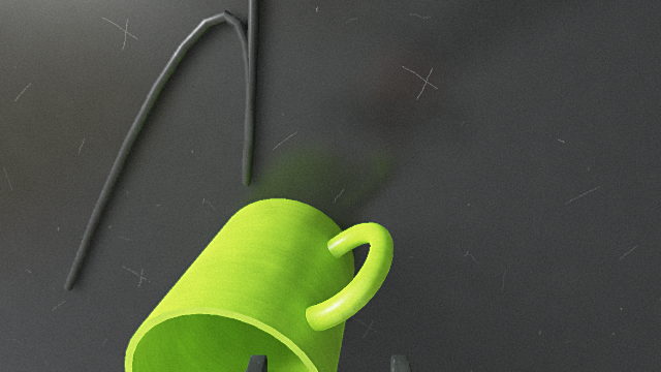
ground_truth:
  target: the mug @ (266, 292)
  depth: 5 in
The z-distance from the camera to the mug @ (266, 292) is 5 in.
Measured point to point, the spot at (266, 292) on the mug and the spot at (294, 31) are 4 in apart.
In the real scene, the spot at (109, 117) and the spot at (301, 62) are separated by 4 in, point to point.
